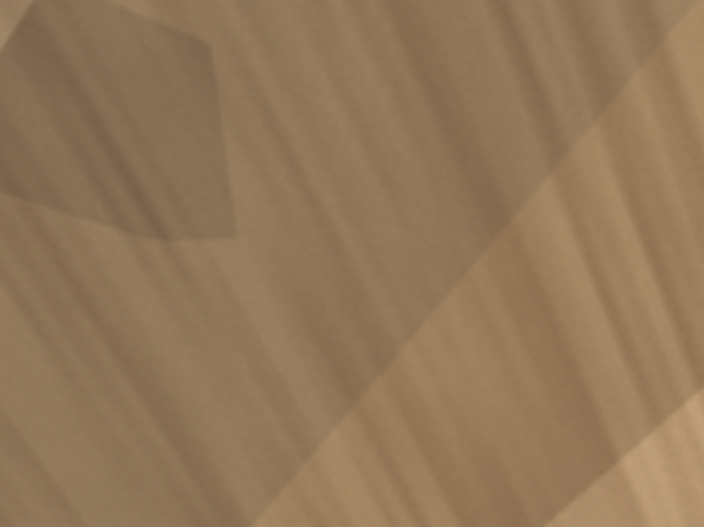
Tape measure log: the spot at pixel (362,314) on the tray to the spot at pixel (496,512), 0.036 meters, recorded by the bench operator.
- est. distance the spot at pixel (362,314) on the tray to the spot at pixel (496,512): 0.036 meters
